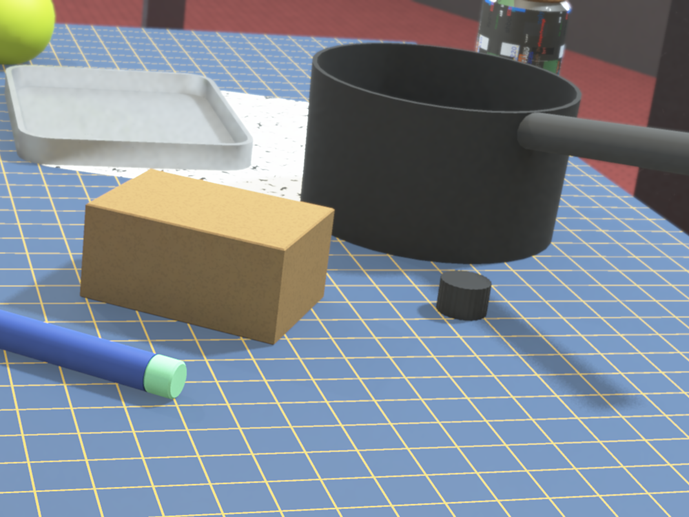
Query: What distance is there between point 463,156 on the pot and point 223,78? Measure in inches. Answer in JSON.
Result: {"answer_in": 17}
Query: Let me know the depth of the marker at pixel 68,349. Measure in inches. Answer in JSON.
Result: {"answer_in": 27.1}
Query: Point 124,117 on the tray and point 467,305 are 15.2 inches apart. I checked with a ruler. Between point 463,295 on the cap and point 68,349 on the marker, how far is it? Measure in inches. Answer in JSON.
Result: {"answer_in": 8.9}
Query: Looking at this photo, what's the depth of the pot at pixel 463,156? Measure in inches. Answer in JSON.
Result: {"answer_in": 34.1}
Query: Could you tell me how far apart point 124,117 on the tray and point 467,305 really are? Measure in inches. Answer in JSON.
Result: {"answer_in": 15.2}
